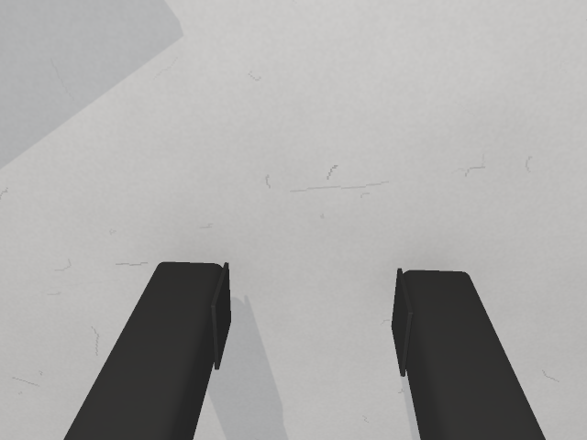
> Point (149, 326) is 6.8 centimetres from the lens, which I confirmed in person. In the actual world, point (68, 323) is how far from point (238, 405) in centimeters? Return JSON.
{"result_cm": 3.4}
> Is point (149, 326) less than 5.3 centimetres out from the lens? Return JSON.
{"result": false}
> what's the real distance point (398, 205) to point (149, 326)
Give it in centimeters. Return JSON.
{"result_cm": 3.9}
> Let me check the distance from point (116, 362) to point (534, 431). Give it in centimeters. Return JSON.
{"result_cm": 4.5}
